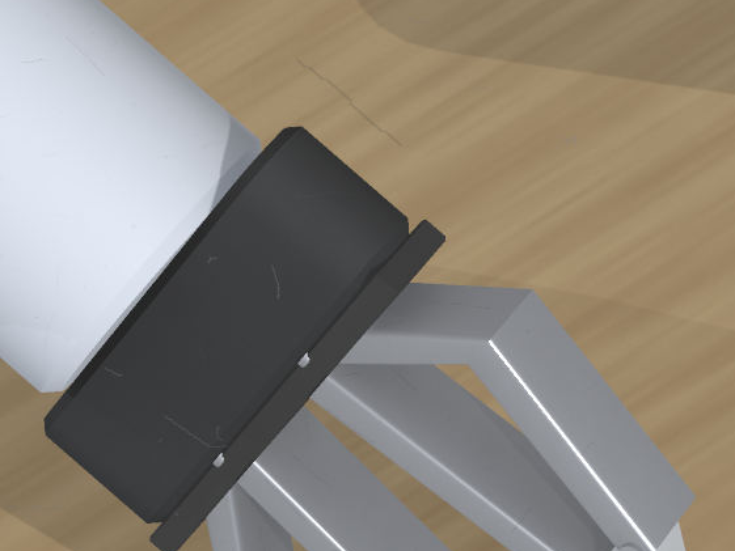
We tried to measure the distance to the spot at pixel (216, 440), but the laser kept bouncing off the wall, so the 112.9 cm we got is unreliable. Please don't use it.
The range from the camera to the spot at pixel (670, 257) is 139.9 cm.
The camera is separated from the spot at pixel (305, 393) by 106.4 cm.
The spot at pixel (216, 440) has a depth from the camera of 107.8 cm.
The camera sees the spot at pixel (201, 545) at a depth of 133.9 cm.
